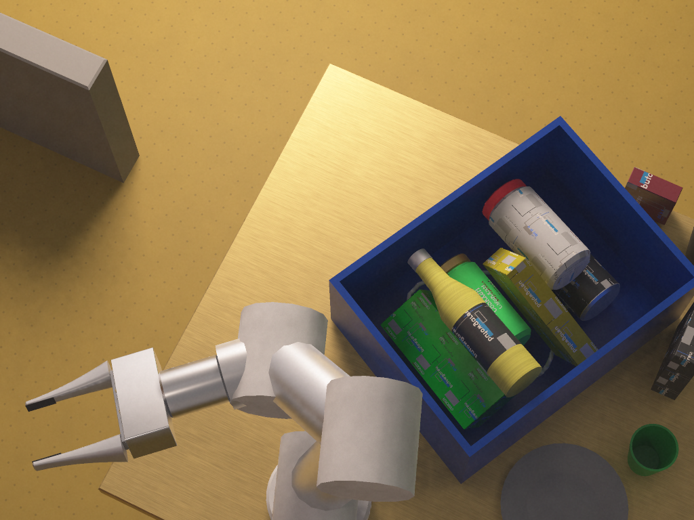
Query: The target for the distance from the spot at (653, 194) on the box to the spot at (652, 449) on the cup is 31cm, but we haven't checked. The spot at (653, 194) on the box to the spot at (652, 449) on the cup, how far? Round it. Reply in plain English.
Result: About 36cm apart.
